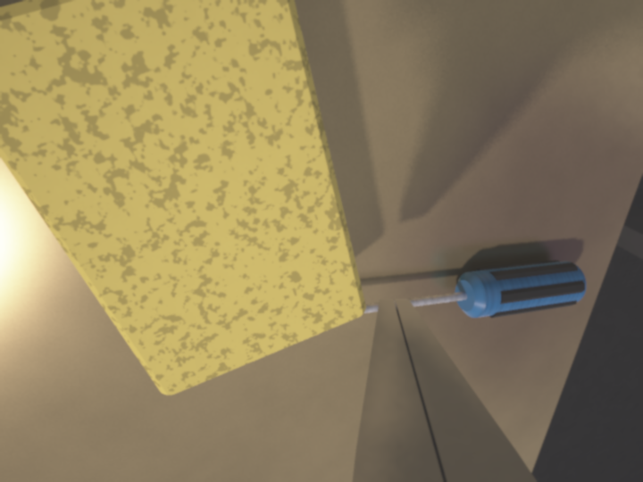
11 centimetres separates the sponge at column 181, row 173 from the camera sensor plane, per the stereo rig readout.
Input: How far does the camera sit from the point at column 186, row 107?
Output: 10.3 centimetres
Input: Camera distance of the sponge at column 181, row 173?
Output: 11 centimetres
